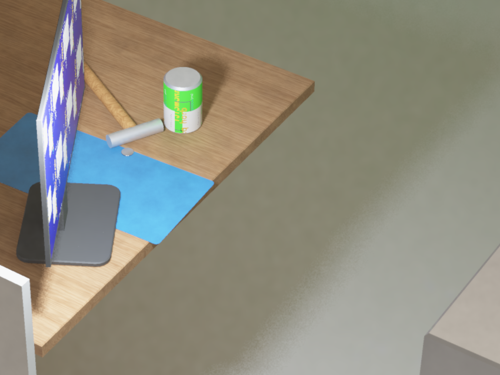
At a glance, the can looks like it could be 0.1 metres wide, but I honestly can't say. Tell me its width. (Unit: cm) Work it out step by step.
Depth ≈ 351.4 cm
Endpoints: (163, 100), (202, 100)
Apparent size = 202 − 163 = 39 px
Focal length ≈ 1850 px
Physical size = depth × apparent size ÷ focal length = 351.4 × 39 ÷ 1850 = 7.4 cm
